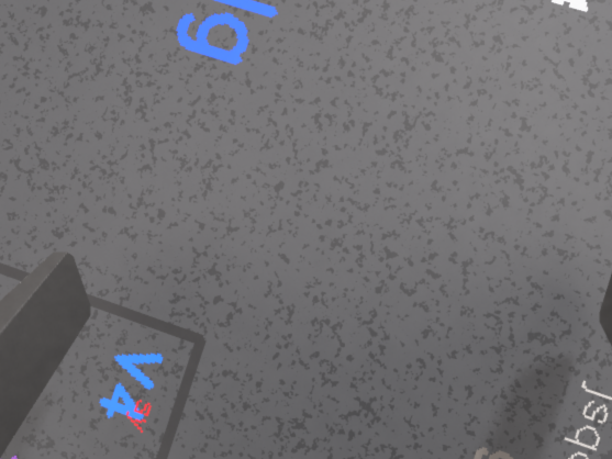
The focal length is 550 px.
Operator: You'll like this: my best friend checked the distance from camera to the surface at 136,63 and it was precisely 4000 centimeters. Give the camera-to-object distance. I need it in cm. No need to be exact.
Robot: It looks closer to 13 centimeters, so I'd double-check that 4000 centimeters.
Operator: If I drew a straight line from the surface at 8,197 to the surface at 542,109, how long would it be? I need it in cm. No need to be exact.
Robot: 12 centimeters
